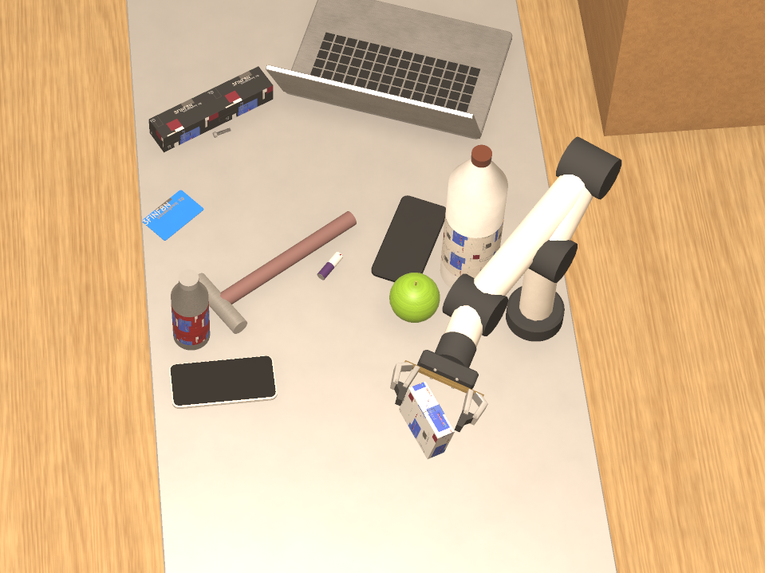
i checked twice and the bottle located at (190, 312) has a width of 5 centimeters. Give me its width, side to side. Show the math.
True span = 5.0 cm (your figure)
There's nothing to calculate: the width is 5.0 cm.
